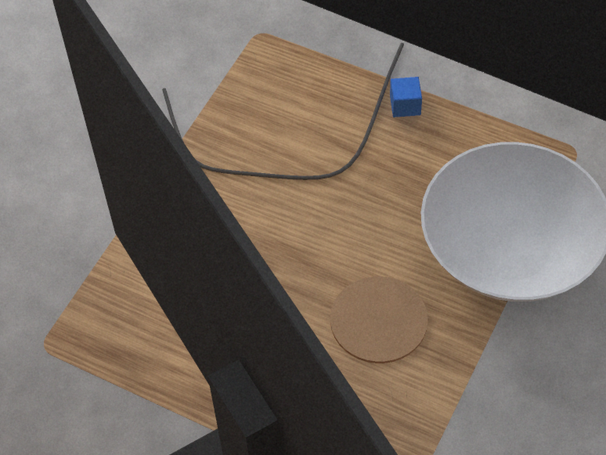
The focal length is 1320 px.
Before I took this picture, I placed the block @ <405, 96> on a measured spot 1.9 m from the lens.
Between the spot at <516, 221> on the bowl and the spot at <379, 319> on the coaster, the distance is 0.247 m.
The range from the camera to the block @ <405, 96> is 1.9 m.
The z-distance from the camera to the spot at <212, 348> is 1.405 m.
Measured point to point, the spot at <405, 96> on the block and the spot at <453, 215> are 0.205 m apart.
